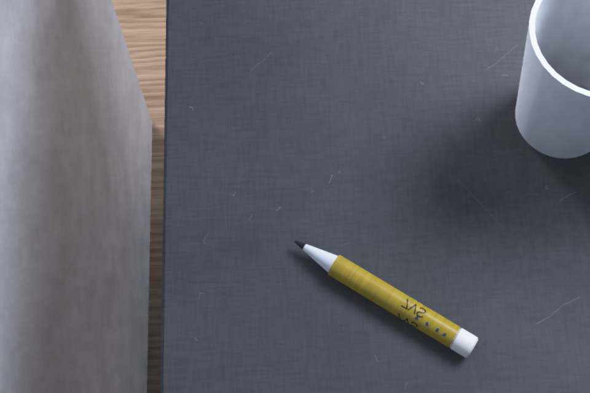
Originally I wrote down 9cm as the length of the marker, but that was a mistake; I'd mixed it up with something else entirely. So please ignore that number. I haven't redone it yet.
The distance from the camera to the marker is 56cm.
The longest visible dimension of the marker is 12cm.
